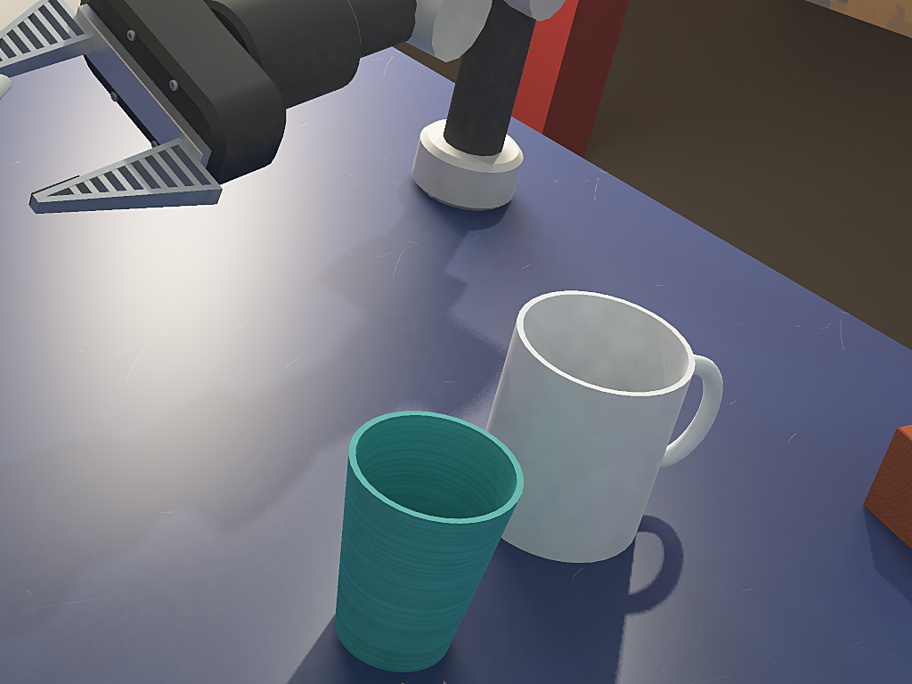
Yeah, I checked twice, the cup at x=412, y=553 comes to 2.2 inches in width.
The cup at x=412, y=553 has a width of 2.2 inches.
